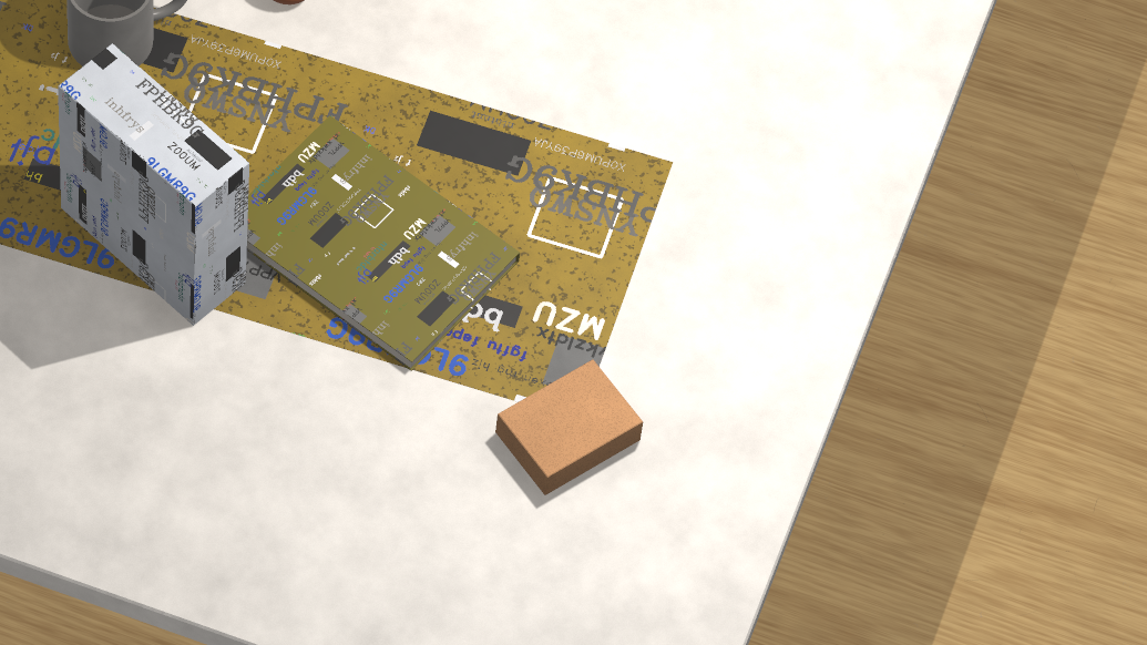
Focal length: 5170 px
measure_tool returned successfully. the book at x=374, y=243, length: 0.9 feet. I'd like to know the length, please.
0.9 feet
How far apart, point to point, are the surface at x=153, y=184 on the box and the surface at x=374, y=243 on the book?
1 foot
